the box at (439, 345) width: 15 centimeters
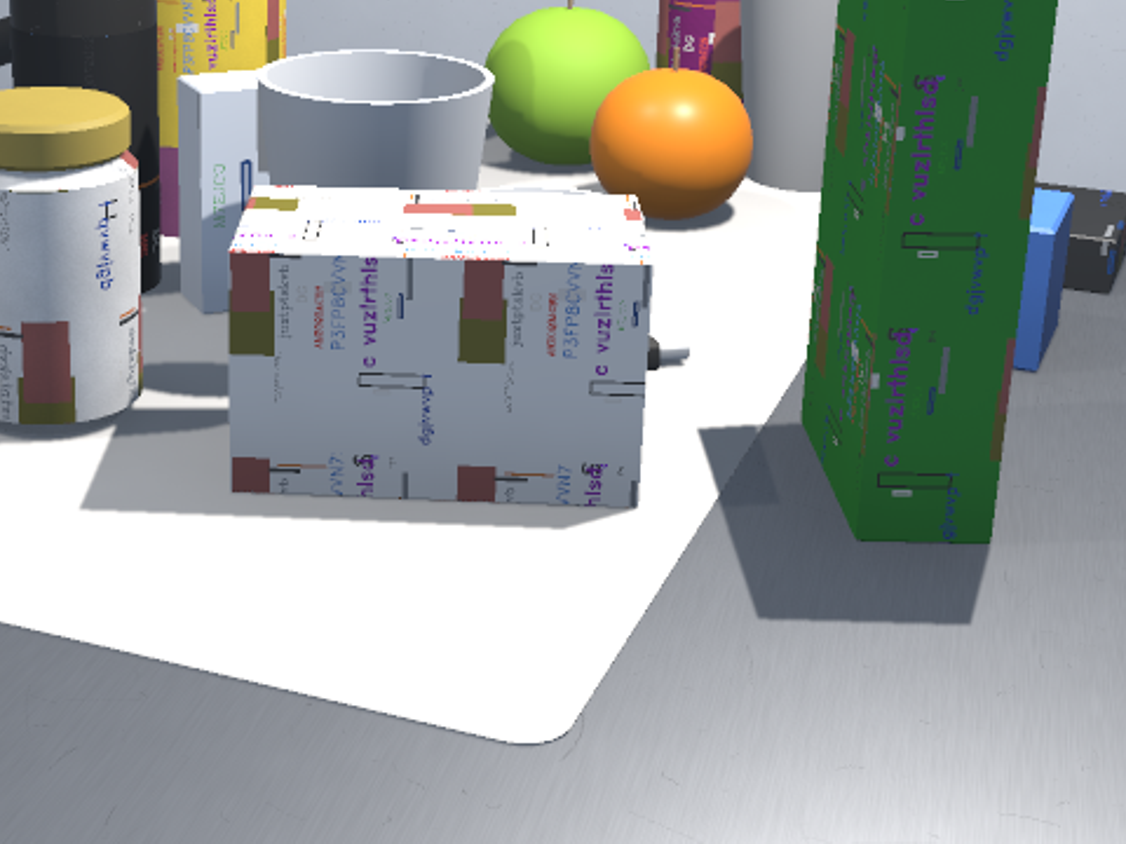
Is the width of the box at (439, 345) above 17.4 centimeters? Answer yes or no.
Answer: No.
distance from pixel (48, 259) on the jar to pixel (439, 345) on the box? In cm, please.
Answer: About 15.6 centimeters.
